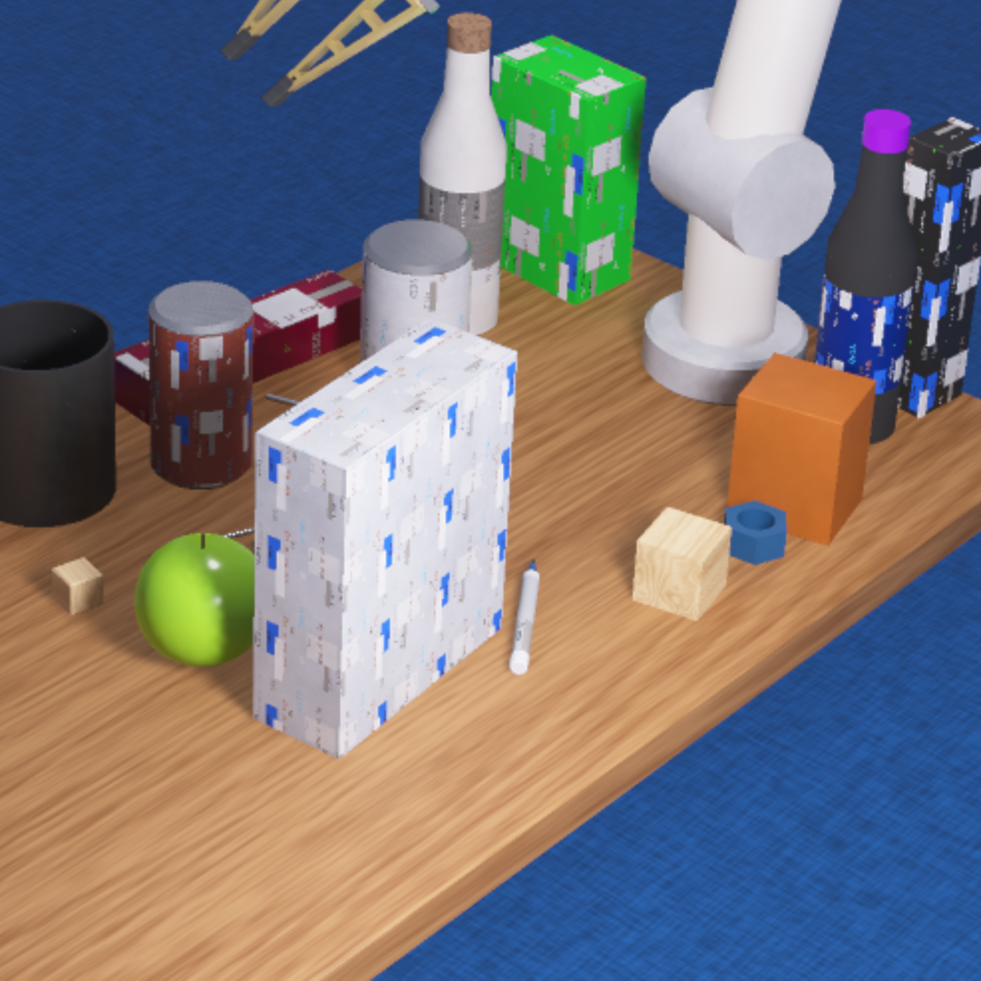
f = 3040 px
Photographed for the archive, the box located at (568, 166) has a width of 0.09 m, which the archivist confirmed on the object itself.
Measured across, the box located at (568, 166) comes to 0.09 m.
